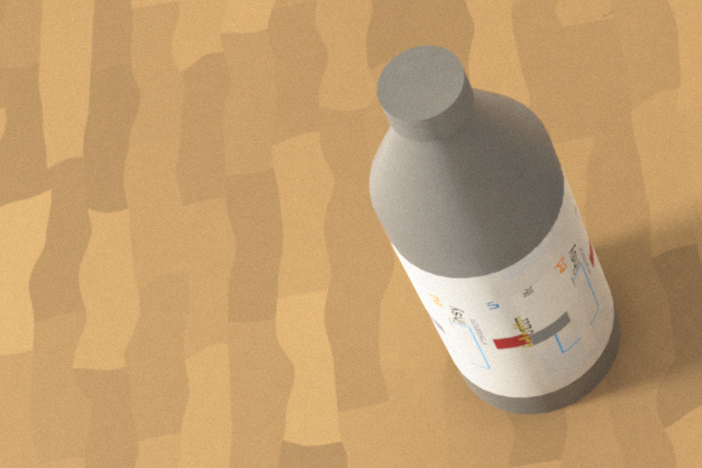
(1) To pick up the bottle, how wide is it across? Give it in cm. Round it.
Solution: 7
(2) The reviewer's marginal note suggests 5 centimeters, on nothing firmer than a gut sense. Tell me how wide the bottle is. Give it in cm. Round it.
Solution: 7
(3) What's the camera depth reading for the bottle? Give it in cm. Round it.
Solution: 81
